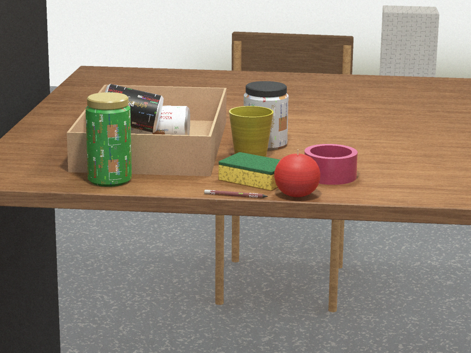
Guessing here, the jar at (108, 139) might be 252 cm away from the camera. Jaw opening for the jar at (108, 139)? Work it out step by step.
Distance ≈ 194.2 cm
Edge pixels: (86, 140), (130, 139)
Apparent size = √((130 − 86)² + (140 − 139)²) = 44 px
Focal length ≈ 1120 px
Actual size = distance × apparent size / focal length = 194.2 × 44 / 1120 = 7.6 cm
